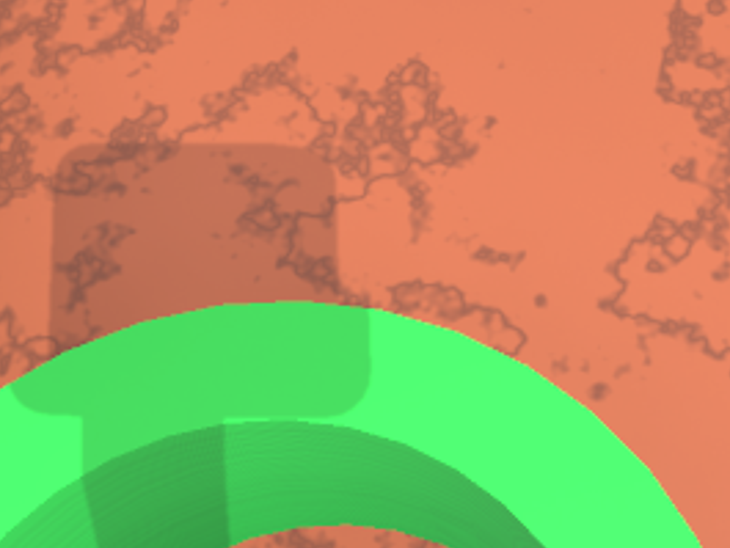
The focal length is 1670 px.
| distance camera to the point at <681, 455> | 9 inches |
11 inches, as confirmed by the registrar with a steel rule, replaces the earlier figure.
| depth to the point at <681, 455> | 11 inches |
